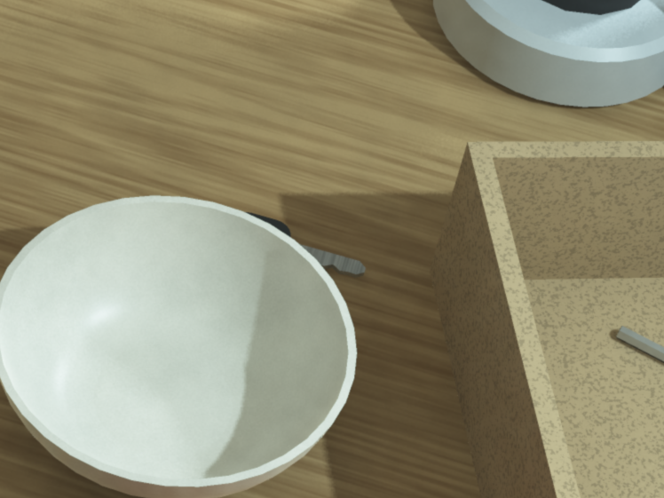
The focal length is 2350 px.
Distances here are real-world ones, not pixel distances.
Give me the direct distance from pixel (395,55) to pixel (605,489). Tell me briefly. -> Approximately 23.2 cm.
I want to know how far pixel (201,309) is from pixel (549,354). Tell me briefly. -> Roughly 13.6 cm.
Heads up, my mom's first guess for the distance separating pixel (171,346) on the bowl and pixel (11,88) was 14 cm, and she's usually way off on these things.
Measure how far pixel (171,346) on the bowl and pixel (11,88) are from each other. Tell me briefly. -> Estimated: 14.8 cm.
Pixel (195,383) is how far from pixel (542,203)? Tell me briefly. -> About 14.9 cm, straight-line.
